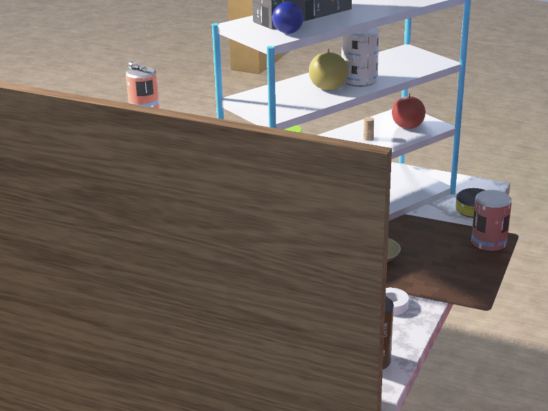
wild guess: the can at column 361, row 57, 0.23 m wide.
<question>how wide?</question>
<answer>Close to 0.07 m.</answer>
